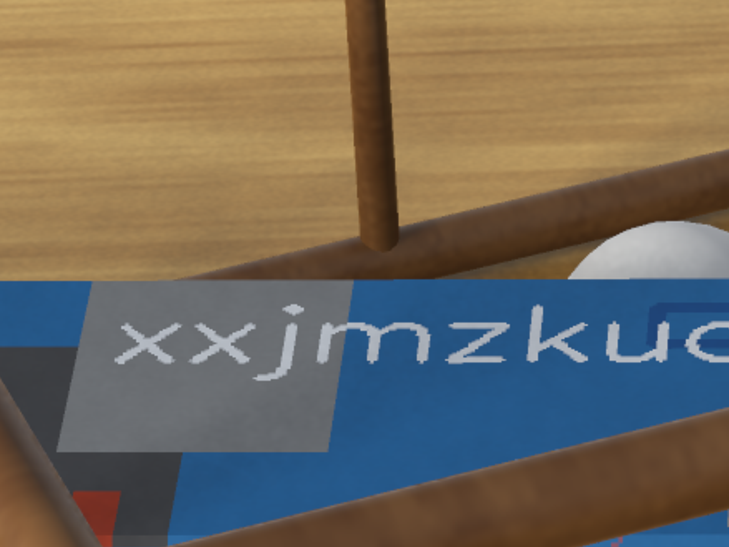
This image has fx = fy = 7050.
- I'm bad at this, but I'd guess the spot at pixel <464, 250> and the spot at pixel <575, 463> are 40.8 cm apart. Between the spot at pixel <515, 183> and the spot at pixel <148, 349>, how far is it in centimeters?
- ~10.4 cm.
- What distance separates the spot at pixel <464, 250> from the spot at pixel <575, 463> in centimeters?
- ~29.3 cm.
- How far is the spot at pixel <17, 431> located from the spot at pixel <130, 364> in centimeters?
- ~20.7 cm.
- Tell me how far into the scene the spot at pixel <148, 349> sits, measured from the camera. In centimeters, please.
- ~63.9 cm.
